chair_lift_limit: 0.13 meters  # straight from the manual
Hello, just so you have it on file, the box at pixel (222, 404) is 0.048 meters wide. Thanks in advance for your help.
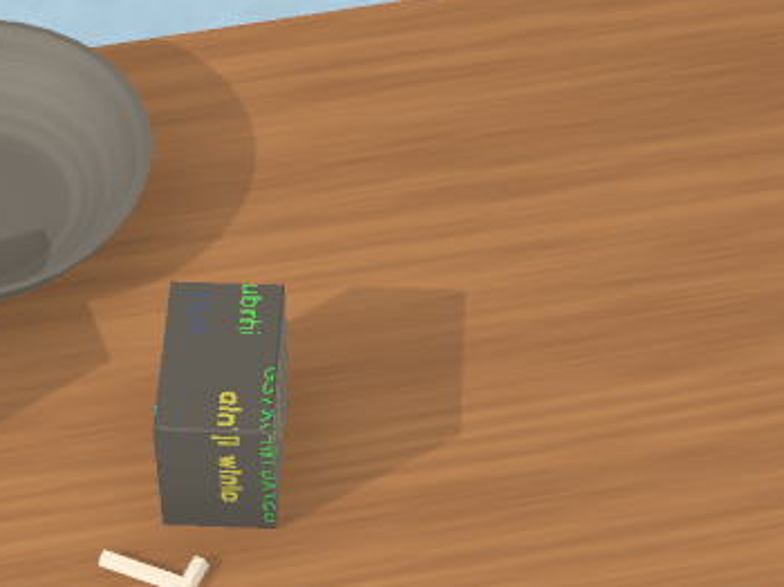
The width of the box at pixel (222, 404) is 0.048 meters.
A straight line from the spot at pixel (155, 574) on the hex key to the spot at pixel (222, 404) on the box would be 0.073 meters long.
